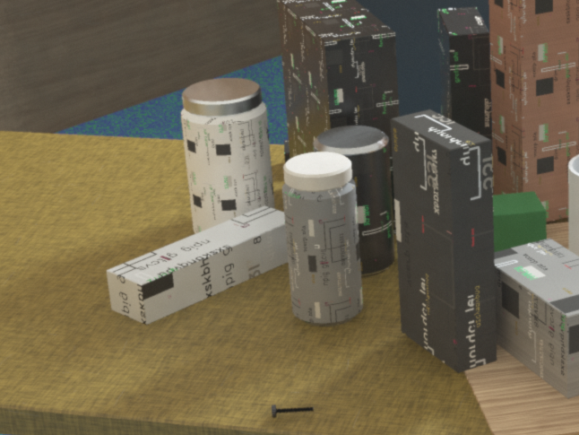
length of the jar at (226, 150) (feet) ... 0.4
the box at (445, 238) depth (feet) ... 4.2
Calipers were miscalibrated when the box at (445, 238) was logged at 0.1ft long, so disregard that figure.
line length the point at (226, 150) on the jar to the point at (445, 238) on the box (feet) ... 1.1
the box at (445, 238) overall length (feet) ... 0.6
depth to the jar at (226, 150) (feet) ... 5
